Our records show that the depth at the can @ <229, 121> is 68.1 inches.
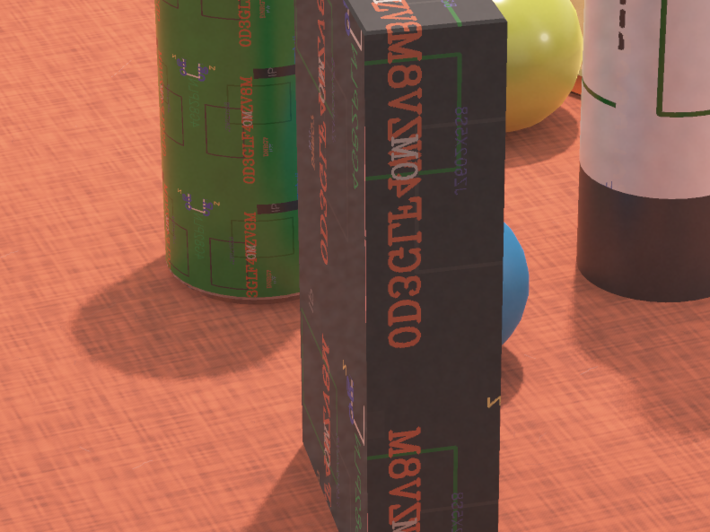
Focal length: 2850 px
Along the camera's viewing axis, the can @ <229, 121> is 68.1 inches out.
